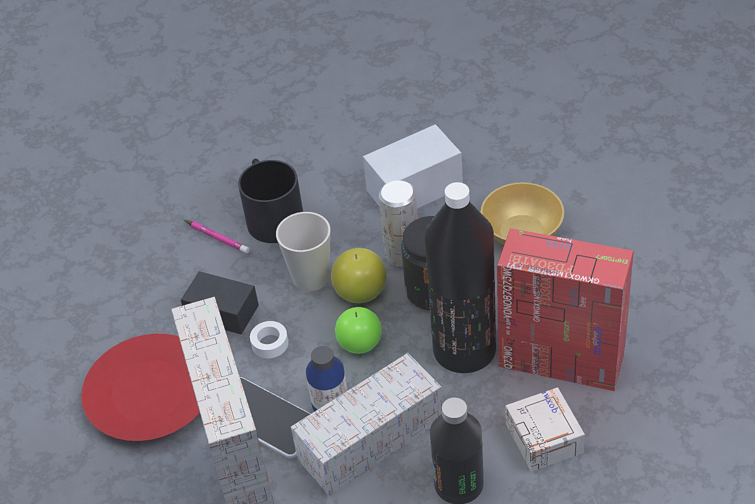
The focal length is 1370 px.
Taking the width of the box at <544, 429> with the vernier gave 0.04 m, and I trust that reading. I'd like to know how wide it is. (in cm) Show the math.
Real size ≈ 4.0 cm (your figure)
No estimate is needed, so the answer is 4.0 cm.
